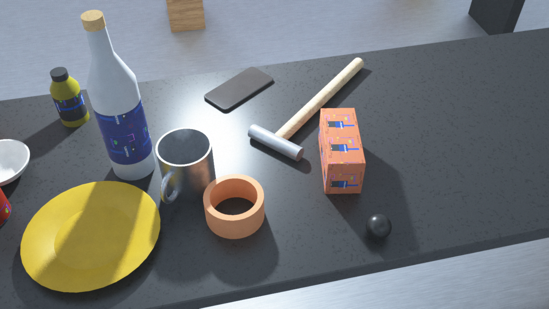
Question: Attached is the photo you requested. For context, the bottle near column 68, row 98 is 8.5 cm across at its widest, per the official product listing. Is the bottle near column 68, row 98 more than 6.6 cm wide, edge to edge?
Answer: Yep

